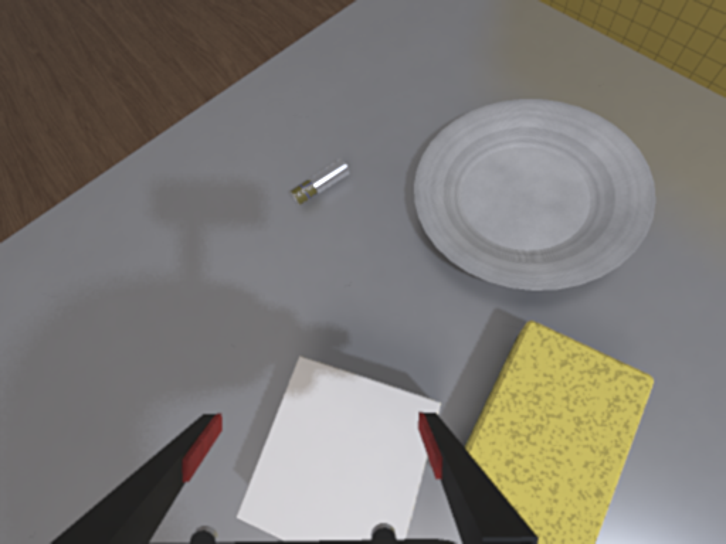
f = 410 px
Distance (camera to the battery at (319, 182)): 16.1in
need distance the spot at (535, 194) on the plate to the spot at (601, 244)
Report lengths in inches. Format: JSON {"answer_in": 2.9}
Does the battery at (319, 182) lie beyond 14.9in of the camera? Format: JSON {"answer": true}
